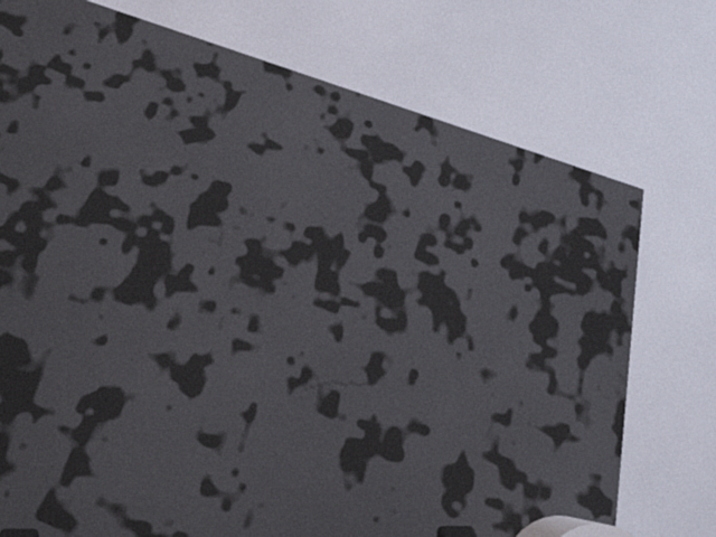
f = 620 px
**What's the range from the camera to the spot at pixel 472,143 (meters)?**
0.155

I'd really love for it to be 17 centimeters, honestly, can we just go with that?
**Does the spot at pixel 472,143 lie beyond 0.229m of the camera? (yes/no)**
No

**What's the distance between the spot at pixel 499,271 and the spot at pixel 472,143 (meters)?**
0.033

